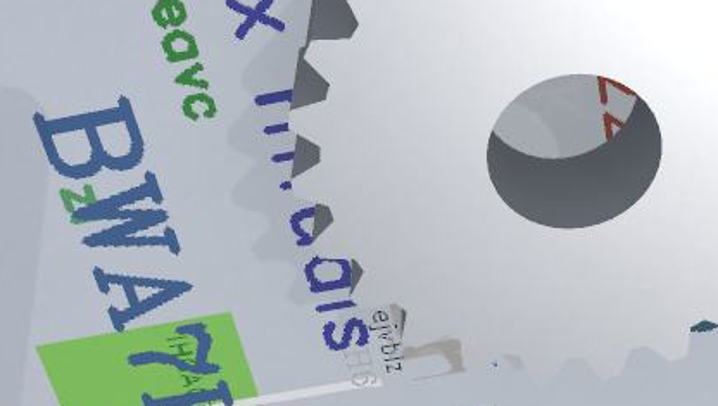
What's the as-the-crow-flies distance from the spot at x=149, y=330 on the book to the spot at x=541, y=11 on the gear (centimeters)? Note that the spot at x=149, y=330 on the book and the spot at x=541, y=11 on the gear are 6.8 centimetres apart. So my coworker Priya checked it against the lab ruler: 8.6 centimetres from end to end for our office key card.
6.8 cm
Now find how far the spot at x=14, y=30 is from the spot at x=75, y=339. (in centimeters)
approx. 4.2 cm
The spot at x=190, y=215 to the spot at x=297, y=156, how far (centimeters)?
approx. 2.2 cm
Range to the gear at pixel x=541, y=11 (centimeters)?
approx. 12.8 cm
